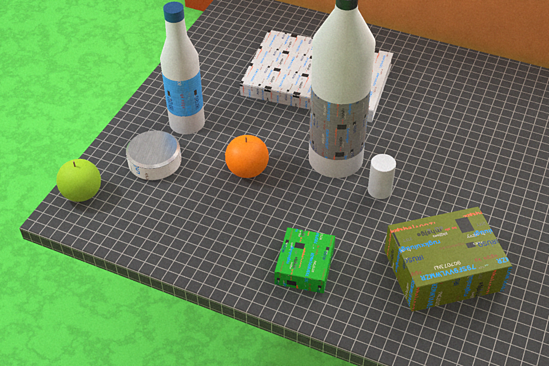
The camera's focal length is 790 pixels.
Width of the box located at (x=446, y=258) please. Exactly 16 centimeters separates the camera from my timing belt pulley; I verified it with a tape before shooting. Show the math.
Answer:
Distance ≈ 109.1 cm
Edge pixels: (393, 270), (500, 245)
Span in the image = √((500 − 393)² + (270 − 245)²) = 110 px
Real span = distance × span in the image ÷ focal length = 109.1 × 110 ÷ 790 = 15.2 cm
